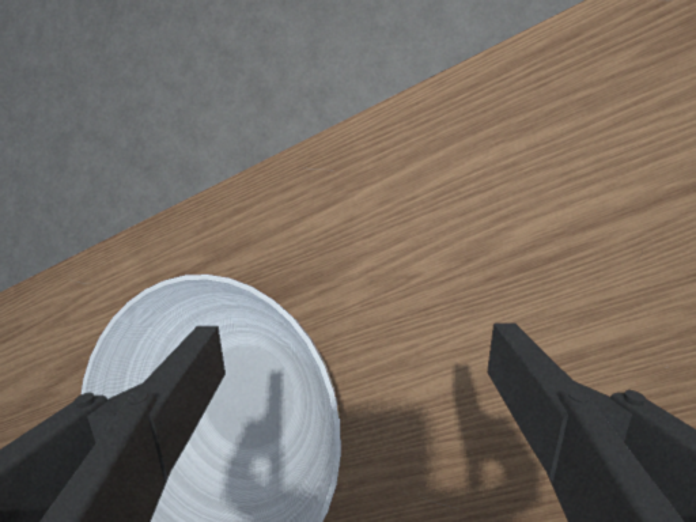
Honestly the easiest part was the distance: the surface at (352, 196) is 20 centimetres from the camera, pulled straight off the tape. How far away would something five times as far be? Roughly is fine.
100 centimetres.
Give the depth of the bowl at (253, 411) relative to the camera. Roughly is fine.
20 centimetres.
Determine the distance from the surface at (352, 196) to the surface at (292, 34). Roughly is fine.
69 centimetres.
